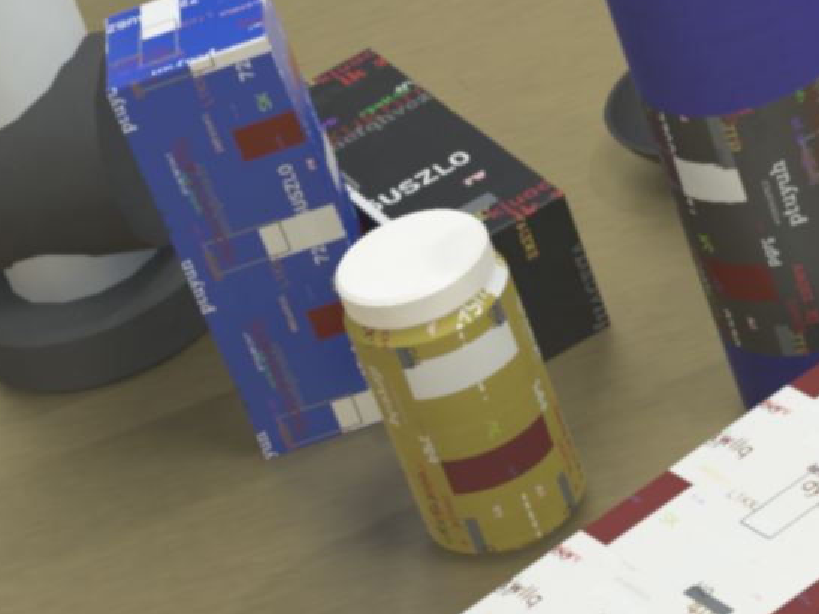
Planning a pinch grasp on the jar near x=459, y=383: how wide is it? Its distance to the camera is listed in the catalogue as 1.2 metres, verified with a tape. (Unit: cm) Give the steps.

Distance ~ 120.0 cm (your figure)
Endpoints: (382, 412), (539, 353)
Apparent size = sqrt((539 - 382)**2 + (412 - 353)**2) = 168 px
Focal length ~ 3510 px
Physical size = distance * apparent size / focal length = 120.0 * 168 / 3510 = 5.7 cm
